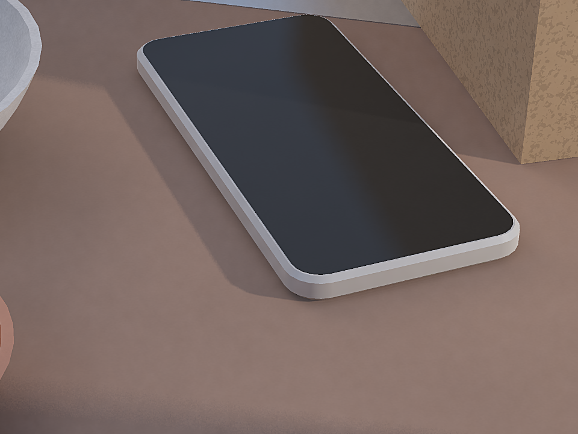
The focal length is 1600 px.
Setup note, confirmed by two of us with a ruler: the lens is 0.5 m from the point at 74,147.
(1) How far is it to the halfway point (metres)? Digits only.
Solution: 0.25
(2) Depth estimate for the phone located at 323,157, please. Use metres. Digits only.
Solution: 0.482
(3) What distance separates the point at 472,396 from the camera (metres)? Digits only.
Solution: 0.404
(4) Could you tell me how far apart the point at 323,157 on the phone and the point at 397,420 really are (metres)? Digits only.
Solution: 0.111
